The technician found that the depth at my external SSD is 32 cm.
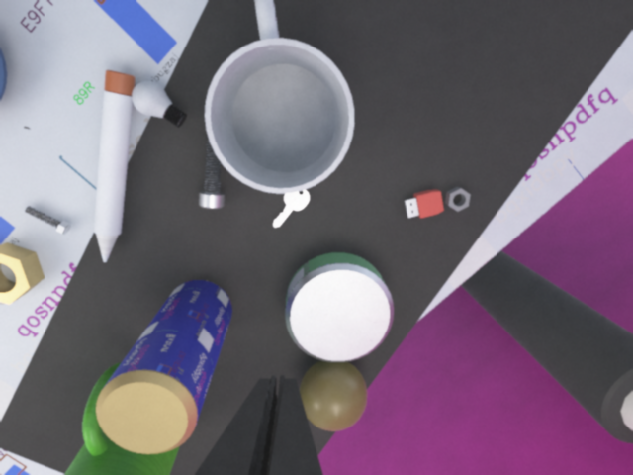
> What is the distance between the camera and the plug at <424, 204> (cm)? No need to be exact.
32 cm
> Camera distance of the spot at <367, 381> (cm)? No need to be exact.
37 cm
